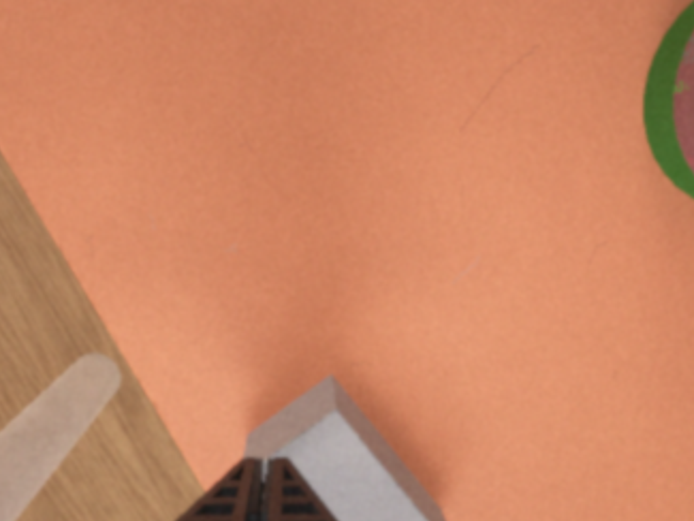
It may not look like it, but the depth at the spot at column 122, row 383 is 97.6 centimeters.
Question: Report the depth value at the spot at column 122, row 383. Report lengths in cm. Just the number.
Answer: 97.6

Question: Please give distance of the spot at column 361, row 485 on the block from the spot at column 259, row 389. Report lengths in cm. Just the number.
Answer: 4.2

